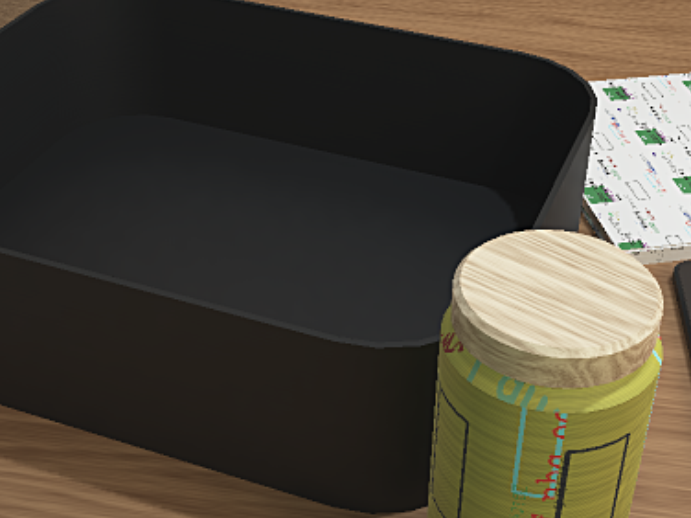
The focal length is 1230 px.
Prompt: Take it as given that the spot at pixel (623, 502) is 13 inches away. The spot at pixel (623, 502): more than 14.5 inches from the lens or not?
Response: no

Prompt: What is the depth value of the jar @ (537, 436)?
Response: 11.9 inches

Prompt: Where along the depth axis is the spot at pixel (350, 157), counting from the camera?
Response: 22.9 inches

